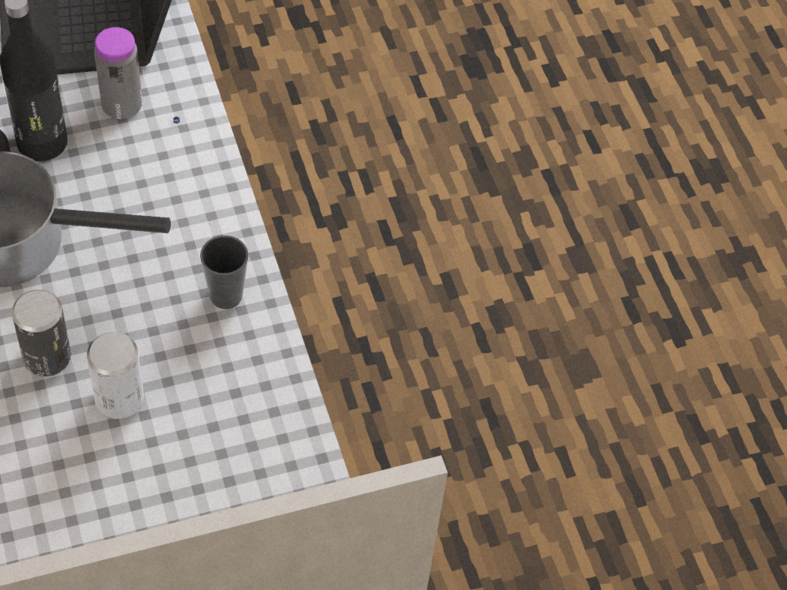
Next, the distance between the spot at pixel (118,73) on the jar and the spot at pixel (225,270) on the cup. 0.34m
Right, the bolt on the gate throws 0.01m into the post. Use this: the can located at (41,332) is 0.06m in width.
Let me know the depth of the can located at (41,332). 2.1m
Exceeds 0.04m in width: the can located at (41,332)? yes
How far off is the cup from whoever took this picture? 2.25m
